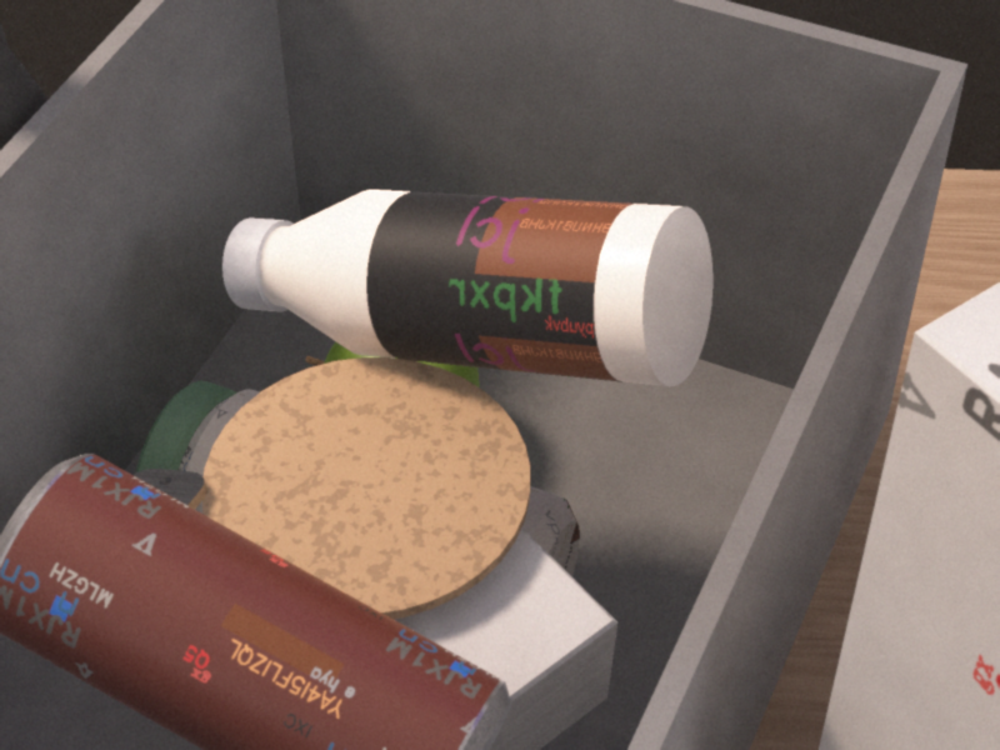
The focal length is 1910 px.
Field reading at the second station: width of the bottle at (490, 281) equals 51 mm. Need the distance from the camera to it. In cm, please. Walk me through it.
True span = 5.1 cm, as given
Endpoints: (462, 365), (472, 195)
Apparent span = sqrt((472 - 462)^2 + (365 - 195)^2) = 170 px
Distance = focal length * true span / apparent span = 1910 * 5.1 / 170 = 57.3 cm
